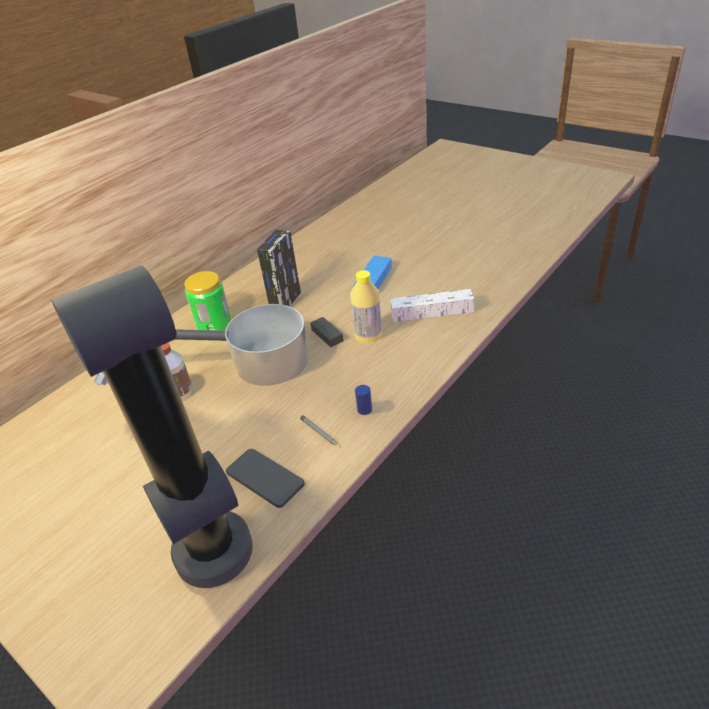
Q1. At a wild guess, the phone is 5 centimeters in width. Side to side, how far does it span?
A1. 6.6 centimeters

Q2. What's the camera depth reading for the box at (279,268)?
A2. 144.2 centimeters

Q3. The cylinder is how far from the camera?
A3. 118.9 centimeters

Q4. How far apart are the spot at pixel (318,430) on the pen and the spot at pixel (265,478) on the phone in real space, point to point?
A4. 14.2 centimeters

